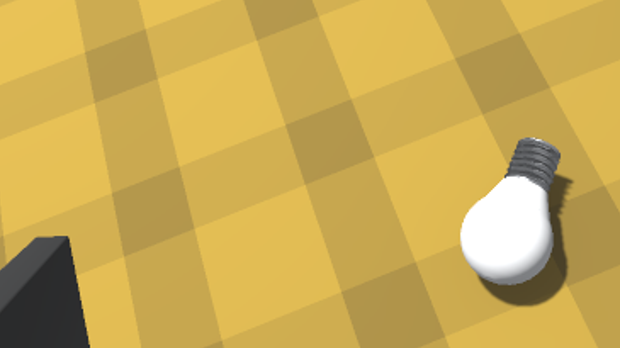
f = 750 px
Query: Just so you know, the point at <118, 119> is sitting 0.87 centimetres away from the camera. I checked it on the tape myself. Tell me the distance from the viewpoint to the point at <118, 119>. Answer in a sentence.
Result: That 0.87 centimetres doesn't fit this picture. I'd estimate 23.9 centimetres.
